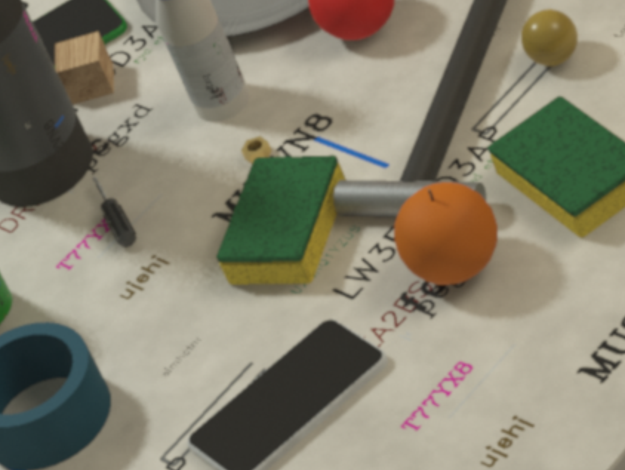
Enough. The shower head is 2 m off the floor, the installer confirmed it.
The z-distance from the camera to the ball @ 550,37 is 2.21 m.
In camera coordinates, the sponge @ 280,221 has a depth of 2.17 m.
